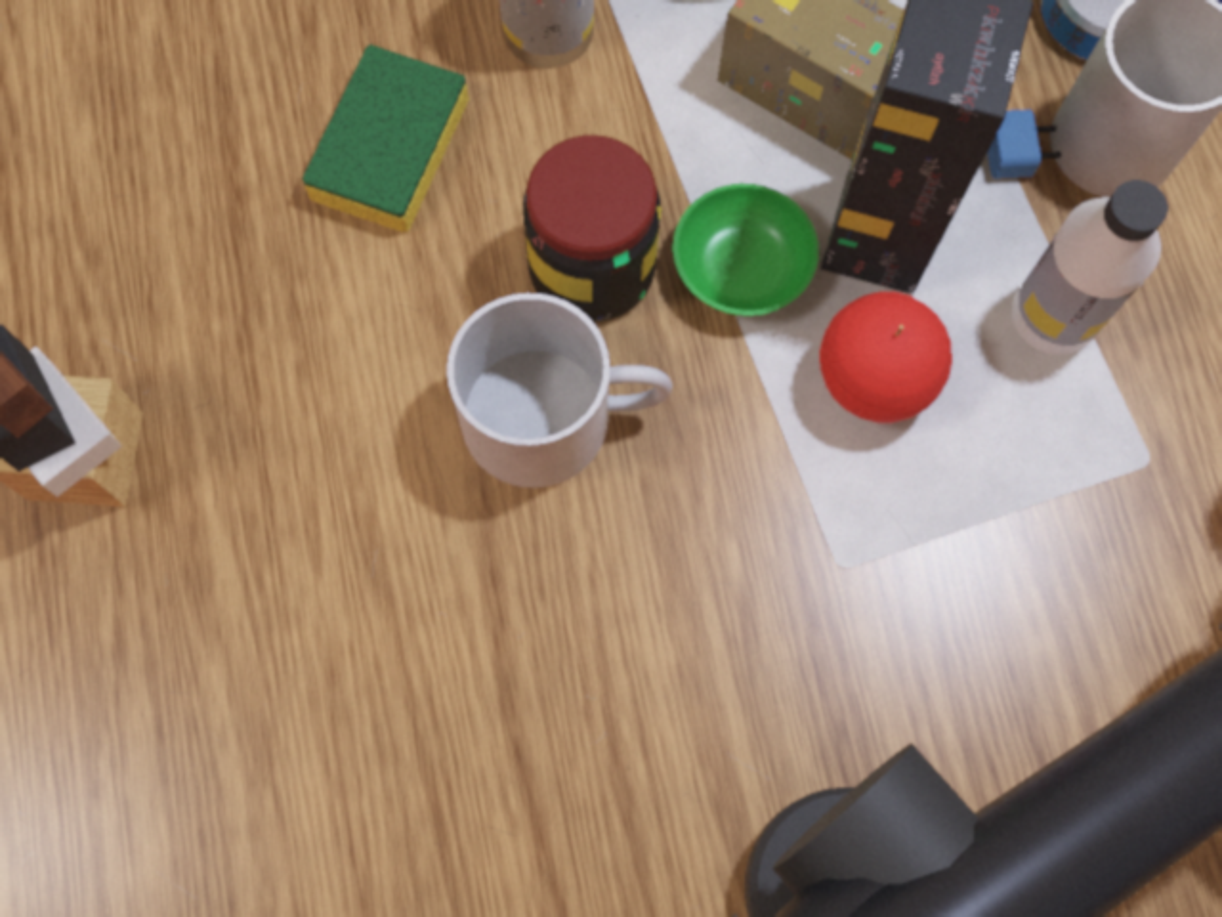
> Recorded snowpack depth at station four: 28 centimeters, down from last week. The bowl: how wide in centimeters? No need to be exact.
The bowl has a width of 9 centimeters.
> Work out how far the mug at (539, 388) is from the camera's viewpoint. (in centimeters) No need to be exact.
The distance from the camera to the mug at (539, 388) is 86 centimeters.
